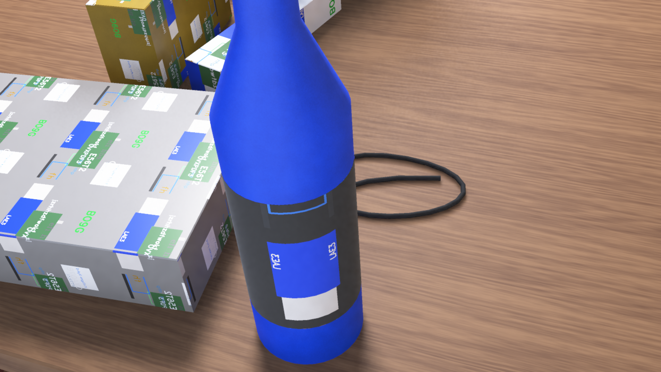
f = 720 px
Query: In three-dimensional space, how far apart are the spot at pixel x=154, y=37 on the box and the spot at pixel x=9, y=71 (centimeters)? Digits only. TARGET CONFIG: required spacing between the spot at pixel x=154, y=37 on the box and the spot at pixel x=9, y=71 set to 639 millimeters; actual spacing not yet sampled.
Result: 21.1
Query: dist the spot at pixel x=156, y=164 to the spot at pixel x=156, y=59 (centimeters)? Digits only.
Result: 16.6
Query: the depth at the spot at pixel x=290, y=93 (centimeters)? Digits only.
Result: 34.9
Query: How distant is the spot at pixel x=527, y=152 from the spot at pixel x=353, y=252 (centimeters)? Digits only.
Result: 25.4
